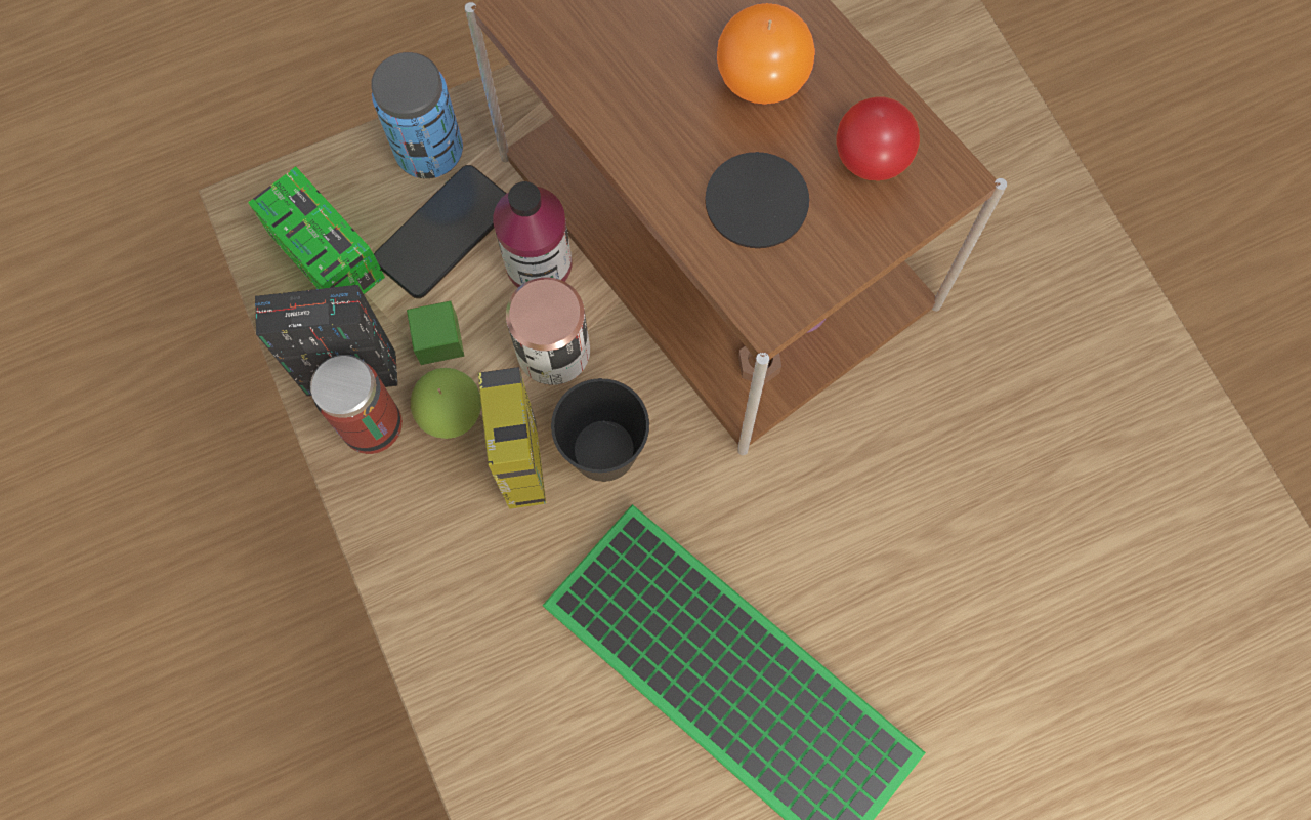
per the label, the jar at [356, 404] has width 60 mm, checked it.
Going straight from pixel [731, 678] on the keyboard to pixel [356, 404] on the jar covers 430 mm.
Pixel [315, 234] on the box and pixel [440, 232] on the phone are 135 mm apart.
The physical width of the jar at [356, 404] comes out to 60 mm.
